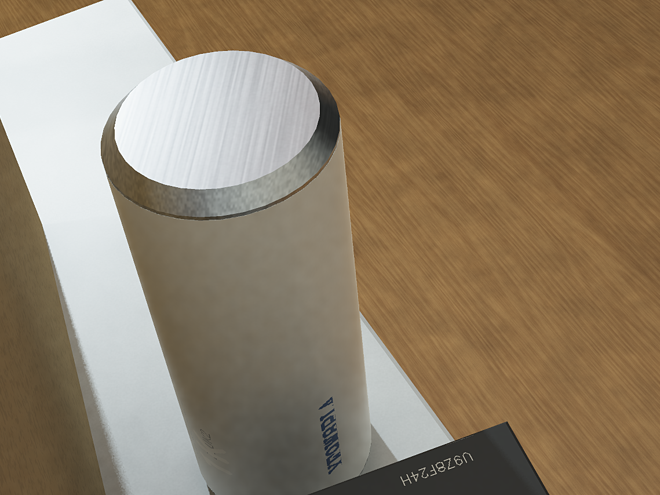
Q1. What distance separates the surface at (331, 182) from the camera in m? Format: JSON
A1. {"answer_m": 0.245}

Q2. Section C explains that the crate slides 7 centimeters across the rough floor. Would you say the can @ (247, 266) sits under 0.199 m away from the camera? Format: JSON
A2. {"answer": false}

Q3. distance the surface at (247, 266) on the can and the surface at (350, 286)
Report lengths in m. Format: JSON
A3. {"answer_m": 0.041}

